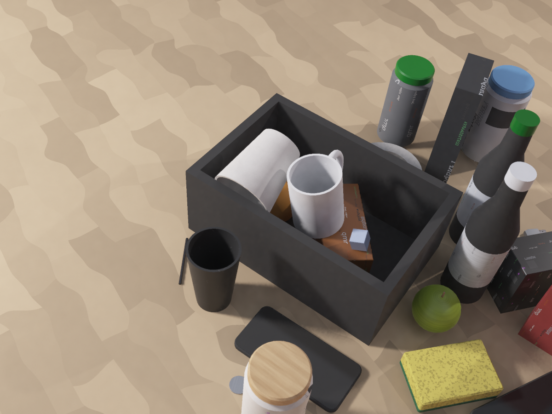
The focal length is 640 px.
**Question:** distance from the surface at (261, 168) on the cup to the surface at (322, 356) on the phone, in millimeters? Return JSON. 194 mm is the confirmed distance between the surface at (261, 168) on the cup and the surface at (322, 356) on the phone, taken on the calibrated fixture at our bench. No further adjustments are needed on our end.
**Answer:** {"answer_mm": 194}

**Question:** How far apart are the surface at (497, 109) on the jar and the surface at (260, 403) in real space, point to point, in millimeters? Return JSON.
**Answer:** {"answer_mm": 460}

